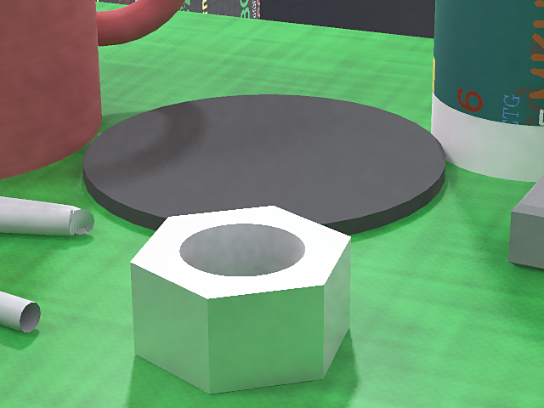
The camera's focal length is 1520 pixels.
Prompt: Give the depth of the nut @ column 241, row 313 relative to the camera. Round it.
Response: around 28 cm

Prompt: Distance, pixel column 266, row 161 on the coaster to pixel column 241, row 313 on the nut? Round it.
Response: around 11 cm

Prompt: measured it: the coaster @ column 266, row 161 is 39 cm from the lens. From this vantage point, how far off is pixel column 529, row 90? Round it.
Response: around 38 cm

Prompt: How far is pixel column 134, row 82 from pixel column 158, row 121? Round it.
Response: around 5 cm

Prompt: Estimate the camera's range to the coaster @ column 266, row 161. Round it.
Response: 39 cm

